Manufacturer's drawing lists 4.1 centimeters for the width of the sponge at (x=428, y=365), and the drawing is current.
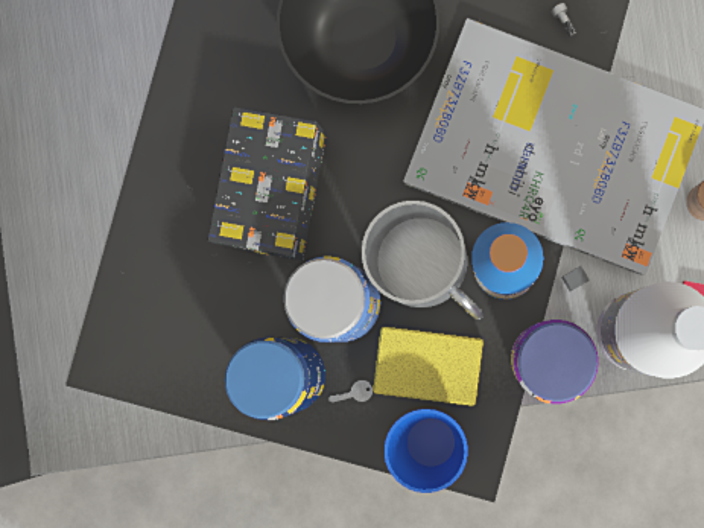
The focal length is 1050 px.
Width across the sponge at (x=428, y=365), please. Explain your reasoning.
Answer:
Physical size = 4.1 cm (from the question)
There's nothing to calculate: the width is 4.1 cm.
